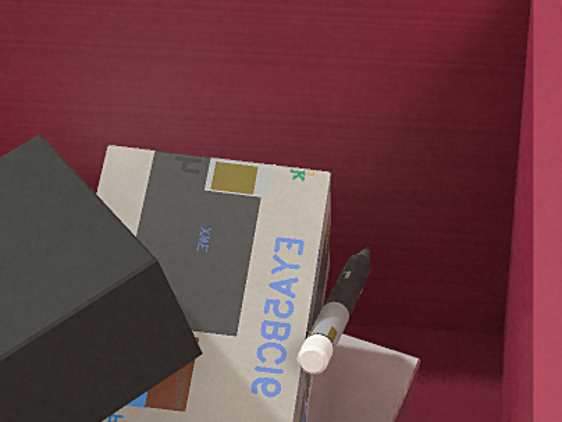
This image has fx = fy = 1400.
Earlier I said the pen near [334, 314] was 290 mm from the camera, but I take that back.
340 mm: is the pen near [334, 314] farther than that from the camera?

yes

